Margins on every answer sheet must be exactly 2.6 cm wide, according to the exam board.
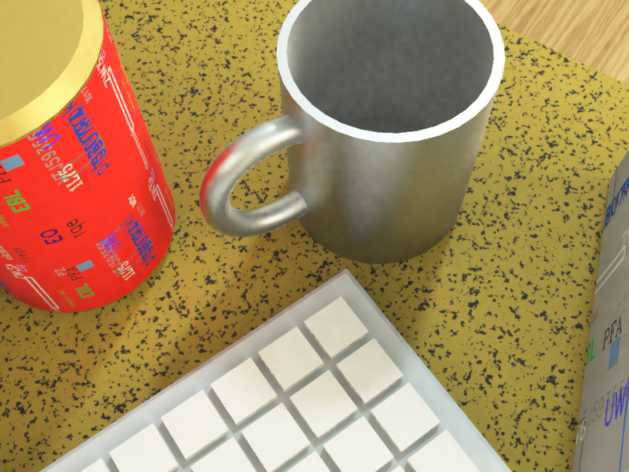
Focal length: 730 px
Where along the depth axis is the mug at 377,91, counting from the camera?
29.3 cm

